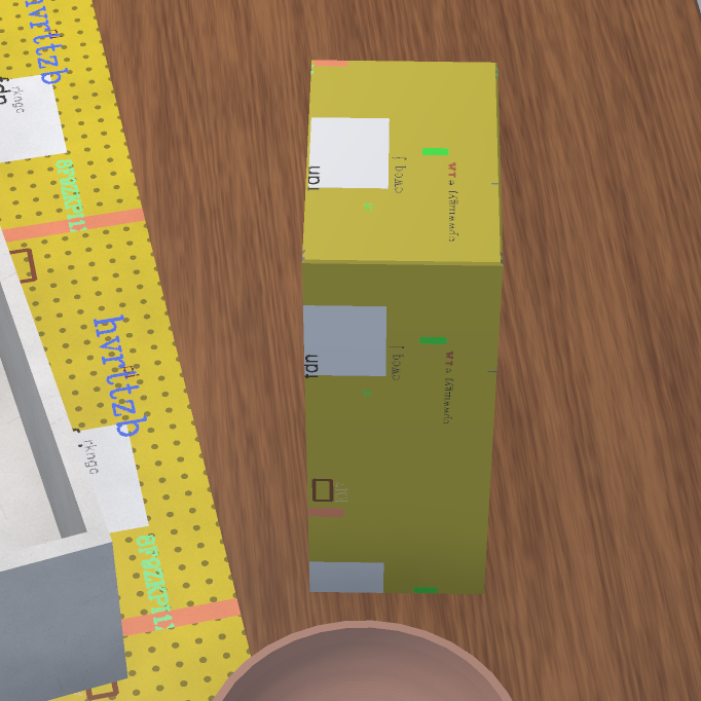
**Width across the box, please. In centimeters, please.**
6.1 centimetres wide.

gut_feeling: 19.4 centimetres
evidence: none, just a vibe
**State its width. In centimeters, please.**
6.1 centimetres, roughly.

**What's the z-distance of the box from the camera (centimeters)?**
Roughly 79.6 centimetres.

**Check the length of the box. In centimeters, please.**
About 18.8 centimetres, I think.

